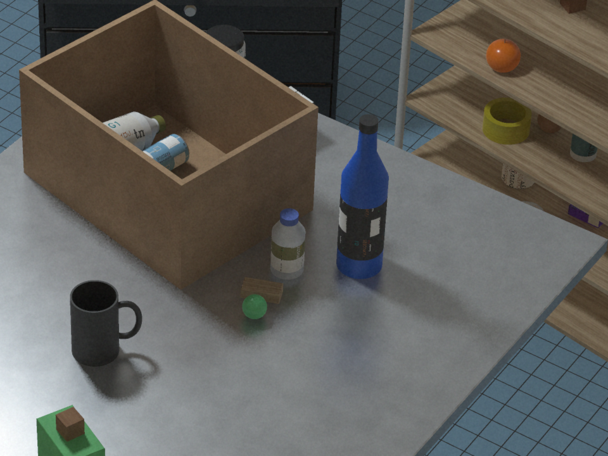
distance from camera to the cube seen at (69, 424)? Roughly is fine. about 3.7 m
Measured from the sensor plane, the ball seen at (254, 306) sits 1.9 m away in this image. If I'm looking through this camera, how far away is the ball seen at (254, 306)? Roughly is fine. 1.9 m
